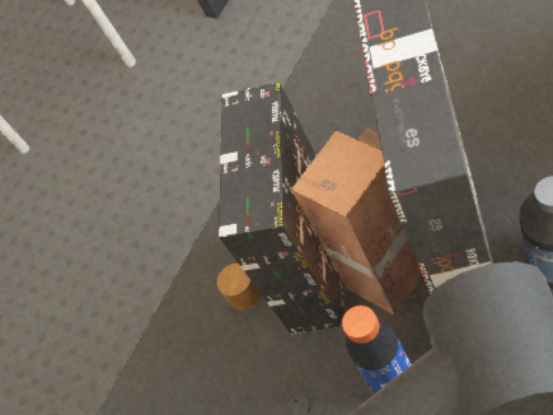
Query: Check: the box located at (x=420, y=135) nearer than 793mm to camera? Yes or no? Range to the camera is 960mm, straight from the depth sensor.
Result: No.
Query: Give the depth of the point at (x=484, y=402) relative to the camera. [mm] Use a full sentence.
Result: The camera is separated from the point at (x=484, y=402) by 774mm.
